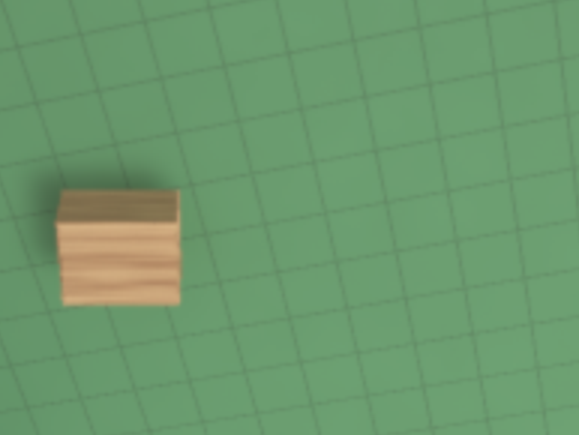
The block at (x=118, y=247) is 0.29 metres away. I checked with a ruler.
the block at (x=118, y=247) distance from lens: 0.29 metres.
